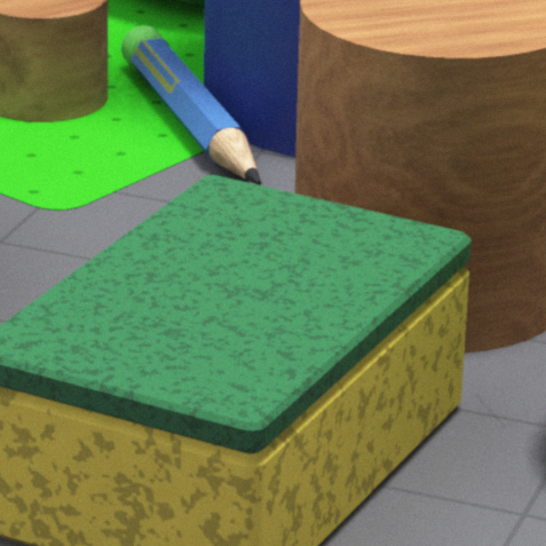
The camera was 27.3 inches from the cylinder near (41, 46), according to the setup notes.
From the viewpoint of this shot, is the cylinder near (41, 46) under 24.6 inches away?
no
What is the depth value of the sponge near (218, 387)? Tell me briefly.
Depth: 19.7 inches.
